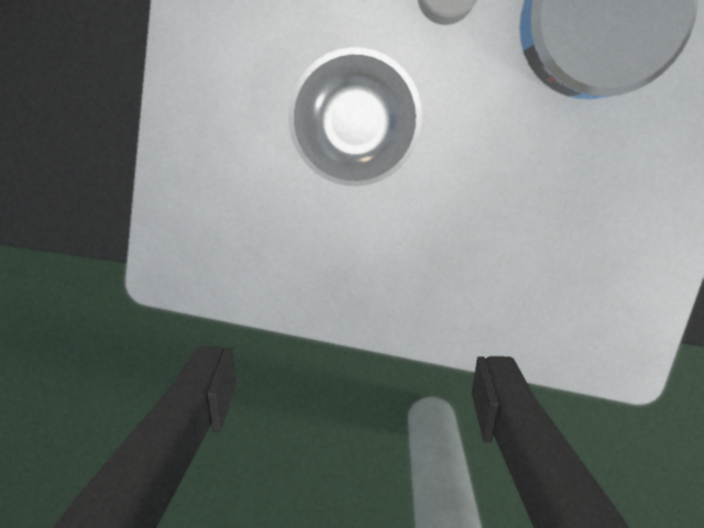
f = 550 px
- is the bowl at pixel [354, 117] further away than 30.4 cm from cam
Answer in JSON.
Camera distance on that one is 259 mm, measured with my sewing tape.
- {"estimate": false}
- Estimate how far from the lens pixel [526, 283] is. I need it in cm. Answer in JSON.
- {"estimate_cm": 27.5}
